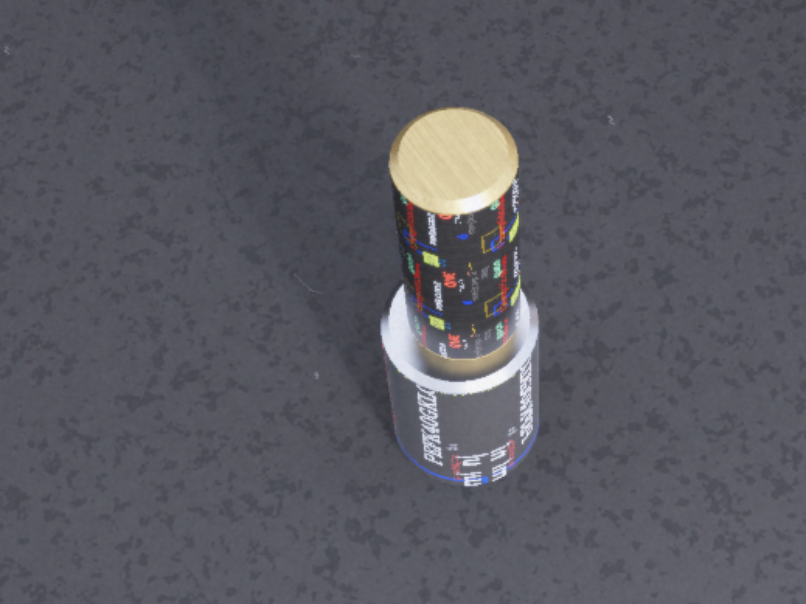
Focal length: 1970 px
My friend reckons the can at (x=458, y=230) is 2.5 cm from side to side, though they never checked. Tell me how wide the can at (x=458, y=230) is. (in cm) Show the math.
Depth ≈ 83.3 cm
Edge pixels: (397, 234), (517, 232)
Apparent size = √((517 − 397)² + (234 − 232)²) = 120 px
Physical size = depth × apparent size / focal length = 83.3 × 120 / 1970 = 5.1 cm
